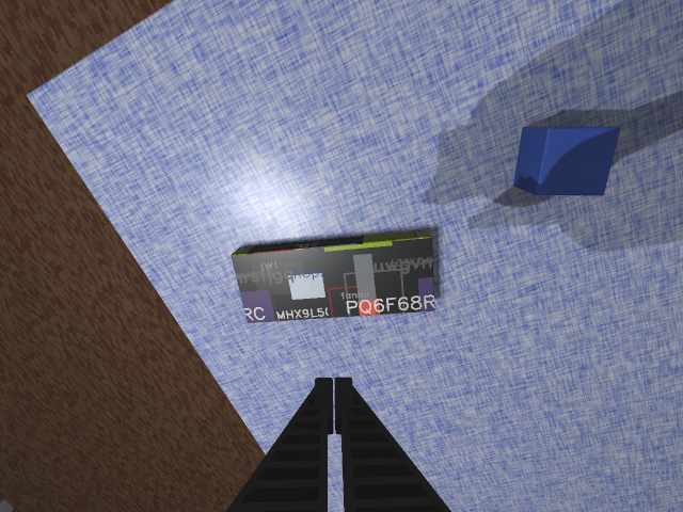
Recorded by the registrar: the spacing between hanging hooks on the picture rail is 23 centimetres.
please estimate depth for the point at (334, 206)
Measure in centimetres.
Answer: 31.8
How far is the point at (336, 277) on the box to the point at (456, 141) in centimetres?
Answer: 15.6
